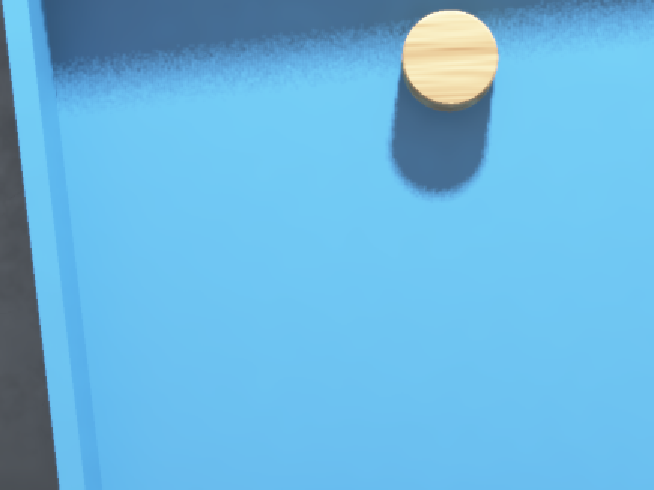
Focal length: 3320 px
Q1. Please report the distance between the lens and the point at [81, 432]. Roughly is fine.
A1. approx. 108 centimeters

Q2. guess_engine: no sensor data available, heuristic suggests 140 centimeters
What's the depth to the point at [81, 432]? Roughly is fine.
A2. approx. 108 centimeters

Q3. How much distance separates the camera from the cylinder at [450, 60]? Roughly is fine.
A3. approx. 112 centimeters

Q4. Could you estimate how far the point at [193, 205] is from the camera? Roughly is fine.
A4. approx. 114 centimeters

